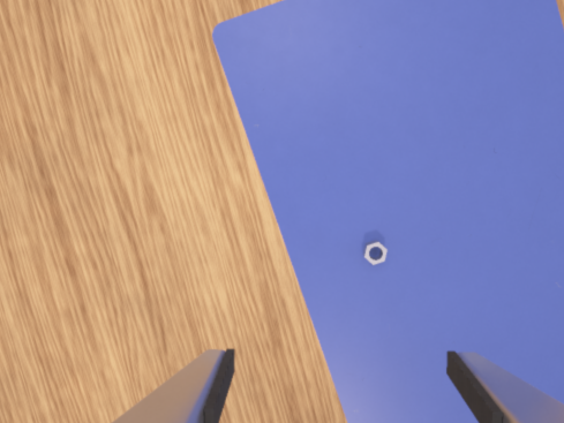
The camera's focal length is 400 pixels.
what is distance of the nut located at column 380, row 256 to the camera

0.252 m

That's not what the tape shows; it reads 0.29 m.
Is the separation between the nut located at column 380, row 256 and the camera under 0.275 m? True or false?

false

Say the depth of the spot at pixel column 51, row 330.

0.311 m

